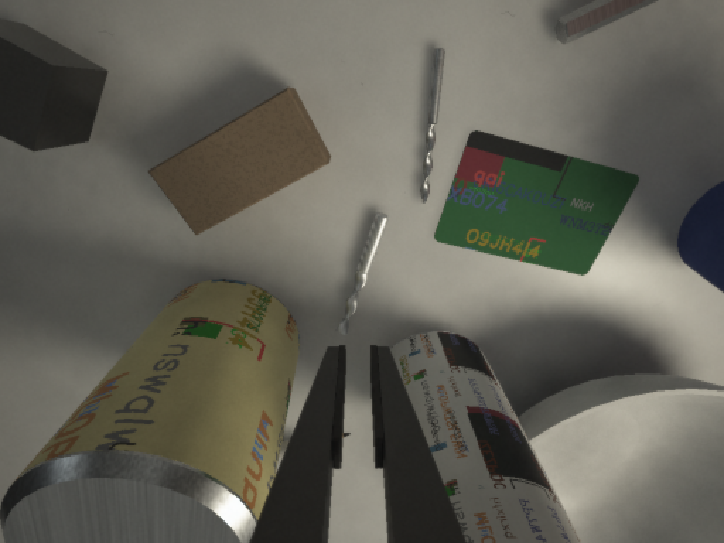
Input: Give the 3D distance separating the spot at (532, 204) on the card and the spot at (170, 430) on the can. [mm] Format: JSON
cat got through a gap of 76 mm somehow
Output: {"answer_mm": 174}
